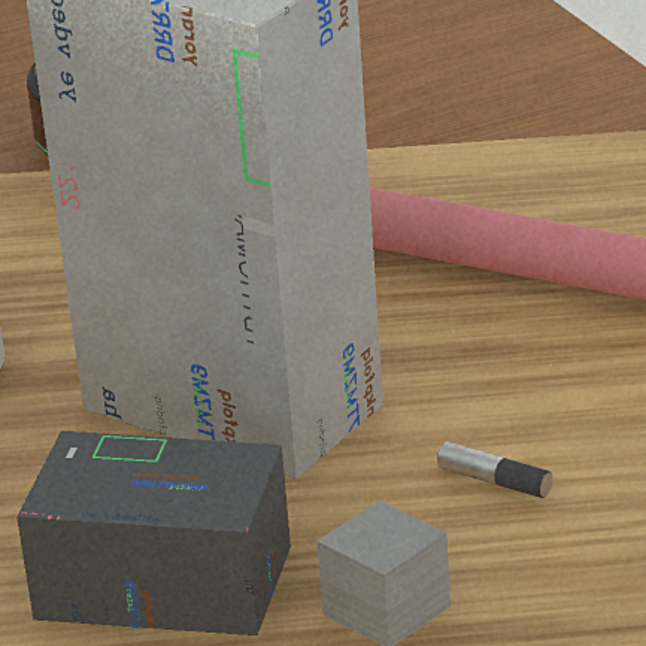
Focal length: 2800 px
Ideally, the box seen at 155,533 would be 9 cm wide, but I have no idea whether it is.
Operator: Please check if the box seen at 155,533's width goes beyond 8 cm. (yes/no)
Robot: No
